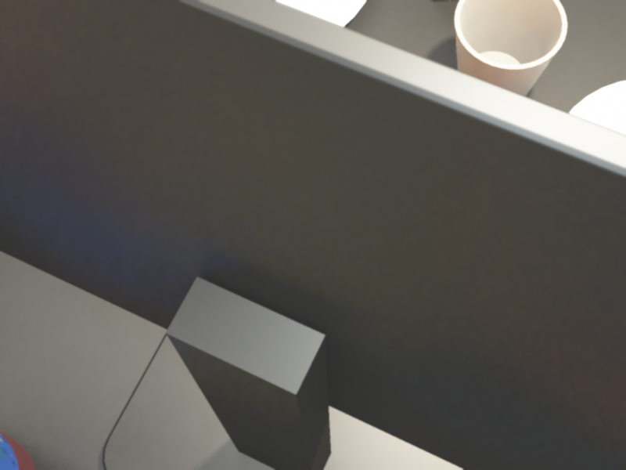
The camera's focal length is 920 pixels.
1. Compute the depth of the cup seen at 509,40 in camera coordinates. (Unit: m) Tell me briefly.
The camera depth at the cup seen at 509,40 is 0.702m.
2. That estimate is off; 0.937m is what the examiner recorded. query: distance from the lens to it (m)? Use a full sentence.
The z-distance from the camera to the cup seen at 509,40 is 0.937m.
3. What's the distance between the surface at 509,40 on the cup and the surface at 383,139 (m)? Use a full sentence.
Taking depth into account, the surface at 509,40 on the cup and the surface at 383,139 are 0.724m apart.
